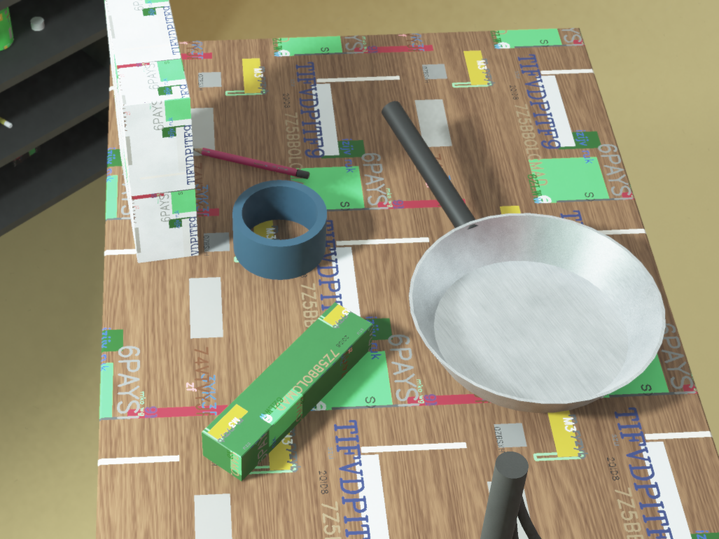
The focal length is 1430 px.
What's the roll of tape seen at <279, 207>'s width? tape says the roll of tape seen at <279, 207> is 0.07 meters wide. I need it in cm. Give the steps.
Actual size = 7.0 cm, as given
No estimate is needed, so the answer is 7.0 cm.
